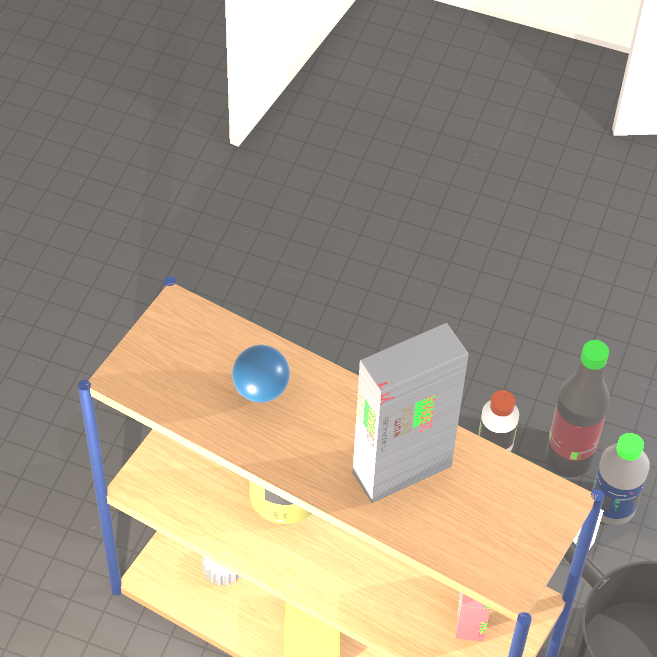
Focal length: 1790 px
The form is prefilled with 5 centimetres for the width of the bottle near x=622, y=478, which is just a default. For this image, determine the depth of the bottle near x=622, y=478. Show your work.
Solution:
Actual span ≈ 5.7 cm
Edge pixels: (597, 471), (643, 486)
Apparent span = √((643 − 597)² + (486 − 471)²) = 48 px
Distance from the camera = focal length × actual span ÷ apparent span = 1790 × 5.7 ÷ 48 = 212.6 cm
